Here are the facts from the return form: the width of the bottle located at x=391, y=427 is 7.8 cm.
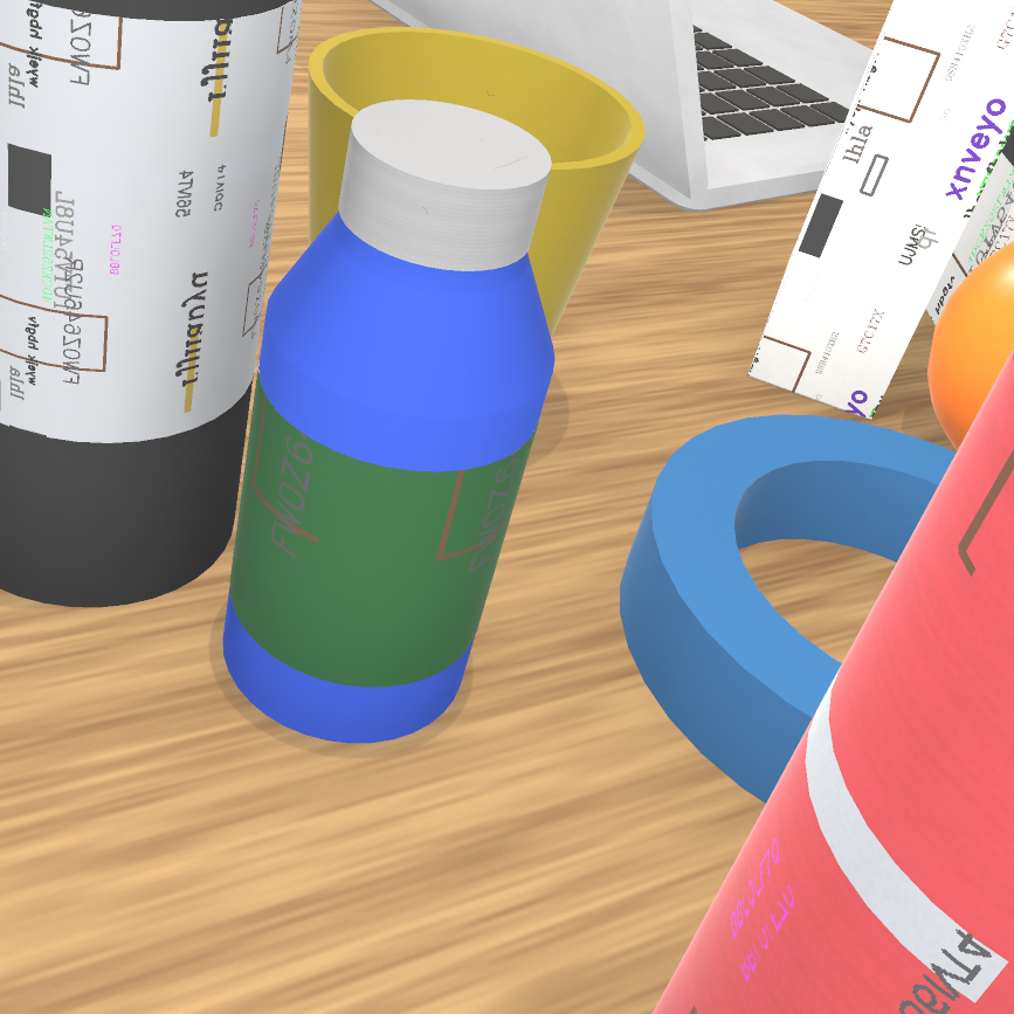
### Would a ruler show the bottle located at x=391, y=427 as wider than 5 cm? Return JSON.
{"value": true}

